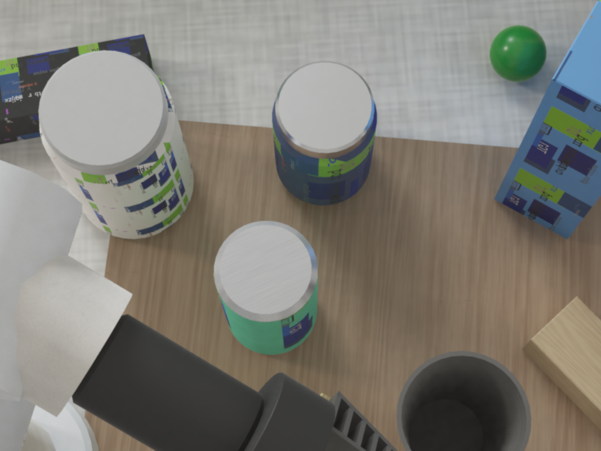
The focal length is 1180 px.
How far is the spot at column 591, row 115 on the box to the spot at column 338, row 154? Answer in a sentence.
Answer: I'd say 6.9 inches.
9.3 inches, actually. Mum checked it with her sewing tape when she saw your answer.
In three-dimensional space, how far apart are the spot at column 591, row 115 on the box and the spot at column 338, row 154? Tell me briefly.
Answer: Based on your figure, 9.3 inches.
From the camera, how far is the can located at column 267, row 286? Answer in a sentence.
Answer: The depth is 39 inches.
